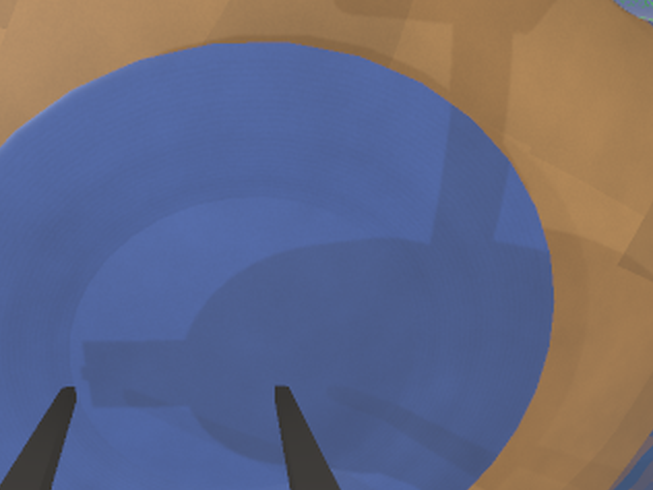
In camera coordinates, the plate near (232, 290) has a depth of 15.8 cm.
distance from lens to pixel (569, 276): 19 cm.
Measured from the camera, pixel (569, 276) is 19 cm away.
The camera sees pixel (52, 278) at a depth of 14.1 cm.
